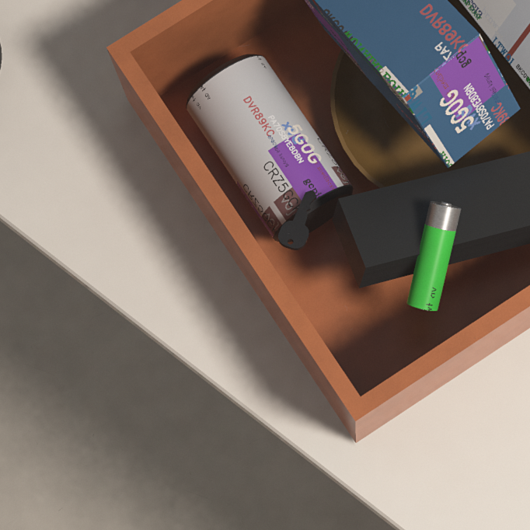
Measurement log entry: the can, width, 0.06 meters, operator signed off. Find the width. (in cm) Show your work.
Actual span ≈ 6.0 cm (your figure)
Answer: 6.0 cm
